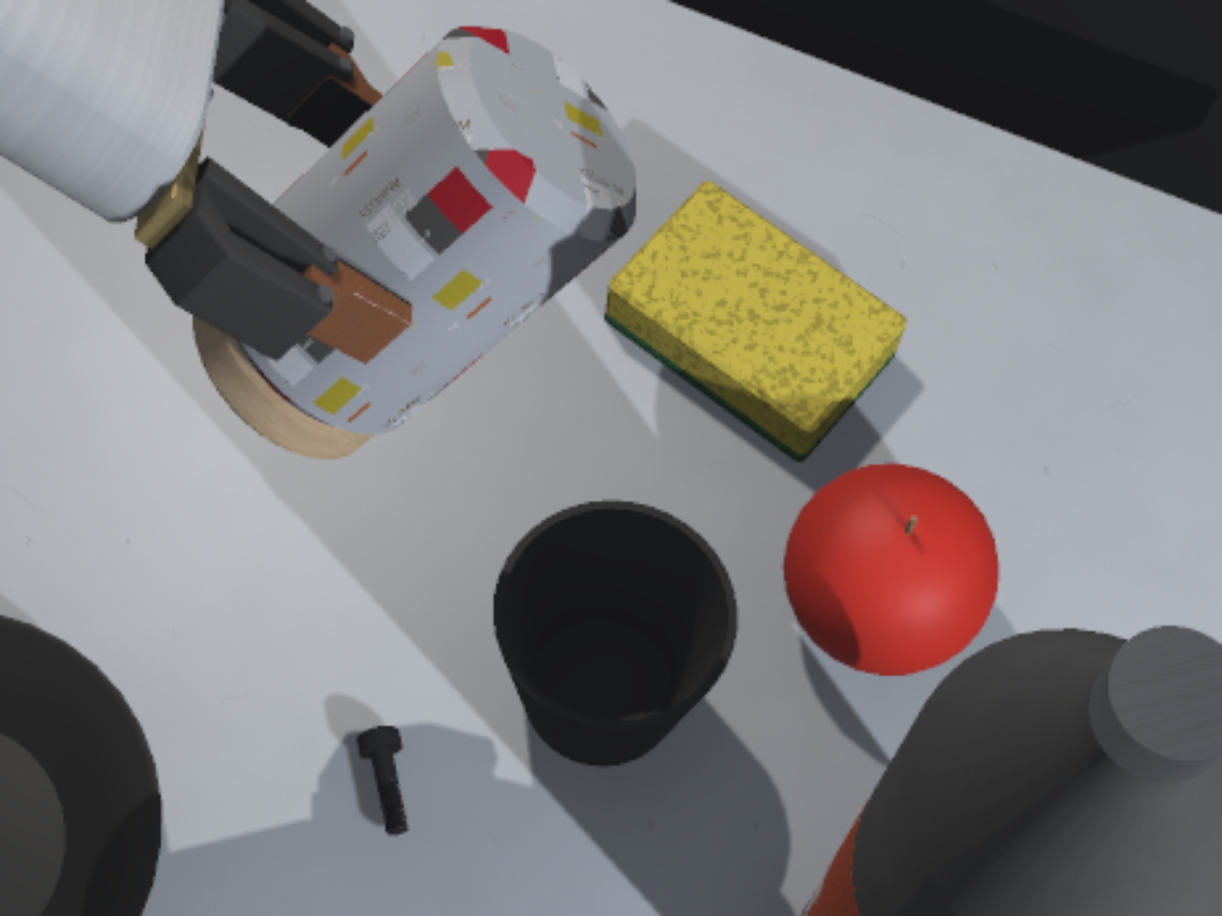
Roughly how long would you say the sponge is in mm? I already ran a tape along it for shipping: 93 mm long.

93 mm.

